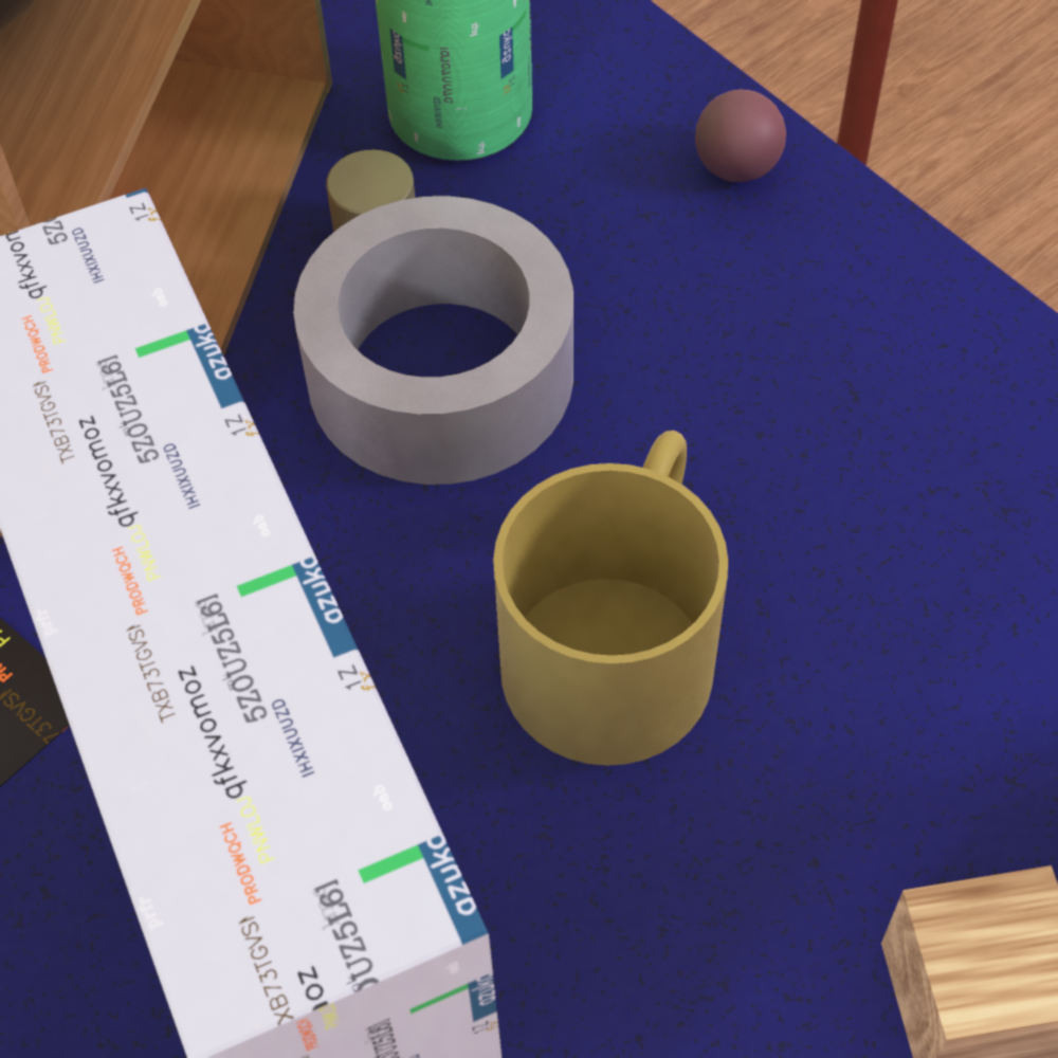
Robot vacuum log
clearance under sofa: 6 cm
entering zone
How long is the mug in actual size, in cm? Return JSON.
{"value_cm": 11}
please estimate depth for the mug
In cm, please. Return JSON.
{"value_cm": 70.6}
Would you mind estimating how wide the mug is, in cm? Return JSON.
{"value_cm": 7.7}
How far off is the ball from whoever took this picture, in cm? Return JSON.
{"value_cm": 79.3}
